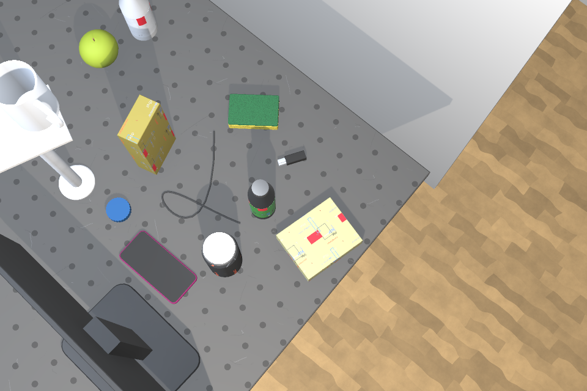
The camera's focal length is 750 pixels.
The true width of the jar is 6.2cm.
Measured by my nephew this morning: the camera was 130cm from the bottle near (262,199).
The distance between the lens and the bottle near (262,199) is 130cm.
